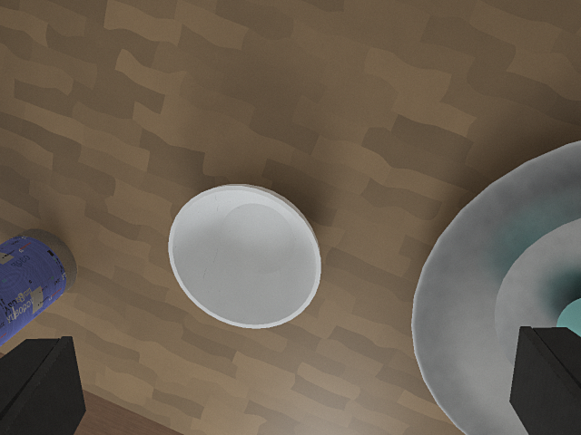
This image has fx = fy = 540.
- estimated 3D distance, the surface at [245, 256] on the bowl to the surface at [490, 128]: 18.7 cm
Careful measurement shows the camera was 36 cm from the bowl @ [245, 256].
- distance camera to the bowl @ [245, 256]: 36 cm
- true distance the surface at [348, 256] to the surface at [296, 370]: 10.3 cm
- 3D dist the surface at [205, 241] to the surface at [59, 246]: 11.7 cm
